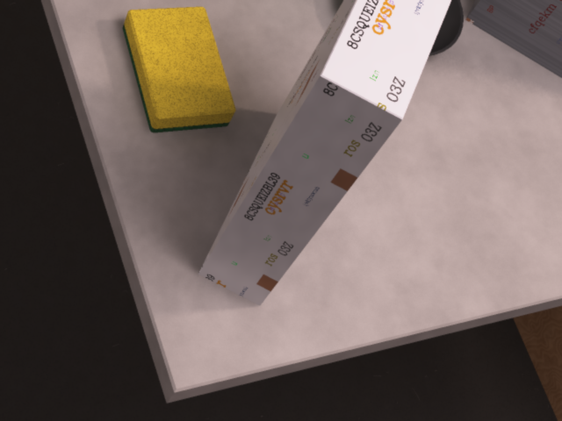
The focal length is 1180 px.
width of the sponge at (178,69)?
7.7 cm or so.

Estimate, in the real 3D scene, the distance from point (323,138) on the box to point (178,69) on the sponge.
Approximately 29.3 cm.

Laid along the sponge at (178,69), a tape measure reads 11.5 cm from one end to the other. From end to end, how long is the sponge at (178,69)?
I'll go with the given 11.5 cm.

